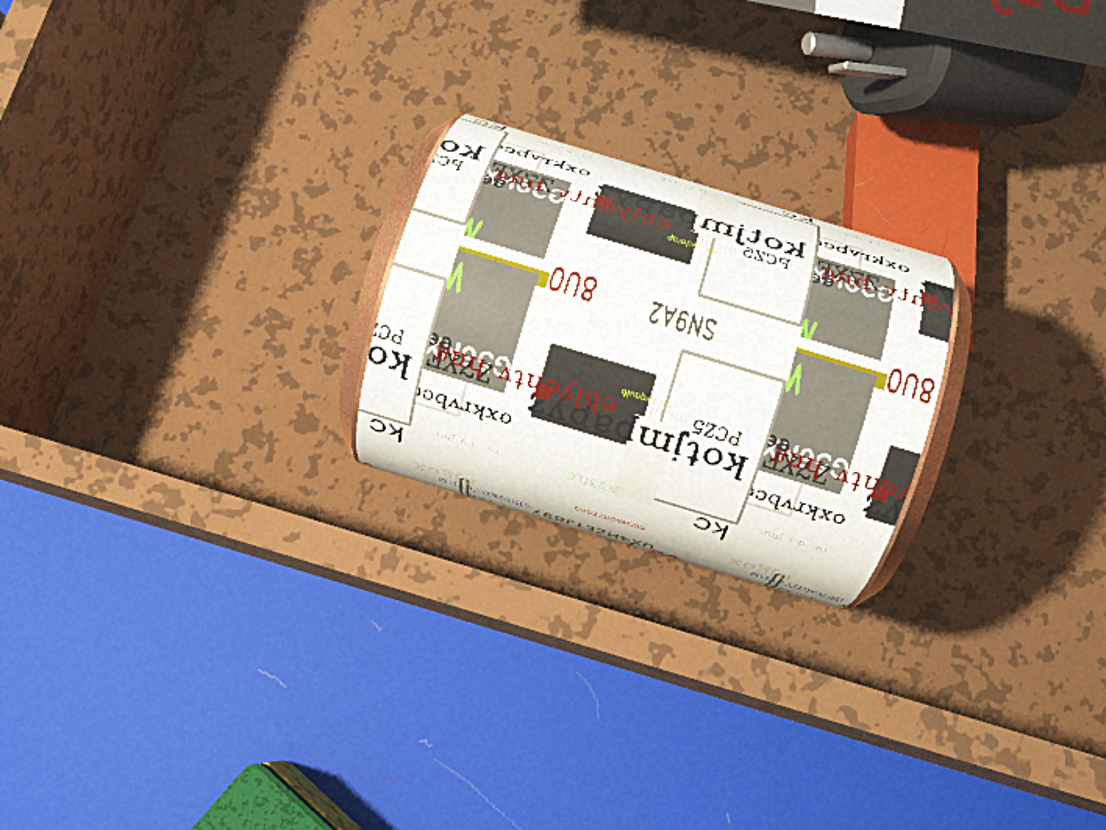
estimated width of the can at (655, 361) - 71 millimetres.
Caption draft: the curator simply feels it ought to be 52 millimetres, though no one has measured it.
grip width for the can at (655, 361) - 71 millimetres.
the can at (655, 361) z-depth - 256 millimetres.
